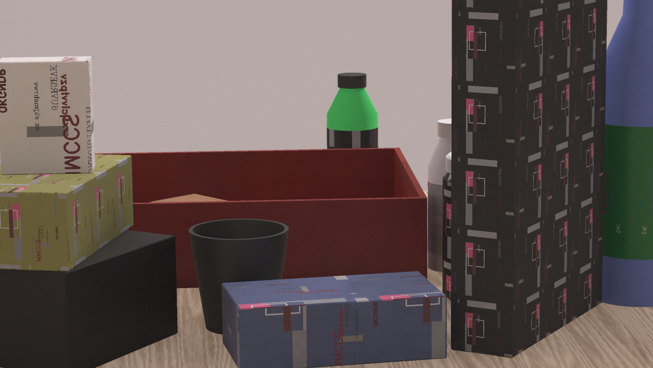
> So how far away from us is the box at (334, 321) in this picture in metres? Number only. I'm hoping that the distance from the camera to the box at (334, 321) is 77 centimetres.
1.37
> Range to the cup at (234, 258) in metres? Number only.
1.44
